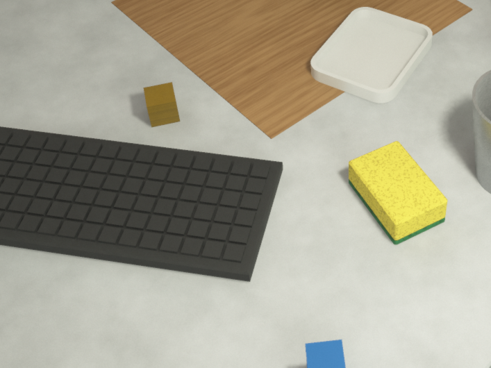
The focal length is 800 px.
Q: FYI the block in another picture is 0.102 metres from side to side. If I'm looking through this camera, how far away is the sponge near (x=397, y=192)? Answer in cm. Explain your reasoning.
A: Real span ≈ 6.2 cm
Opposite edges: (369, 211), (423, 171)
Apparent span = √((423 − 369)² + (211 − 171)²) = 67 px
Depth = focal length × real span / apparent span = 800 × 6.2 / 67 = 74.0 cm
